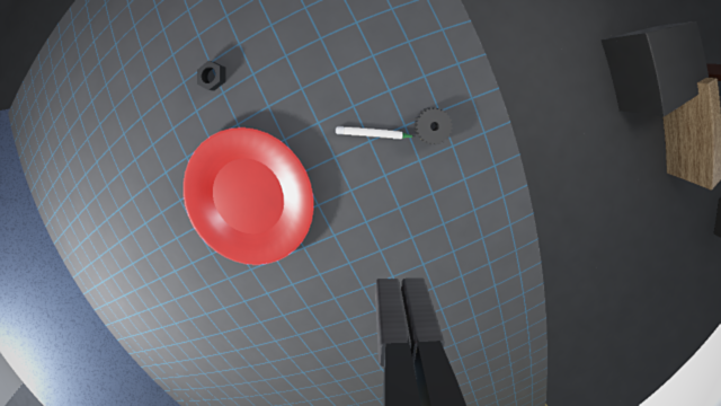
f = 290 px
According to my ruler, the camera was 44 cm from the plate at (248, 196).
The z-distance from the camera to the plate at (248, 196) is 44 cm.
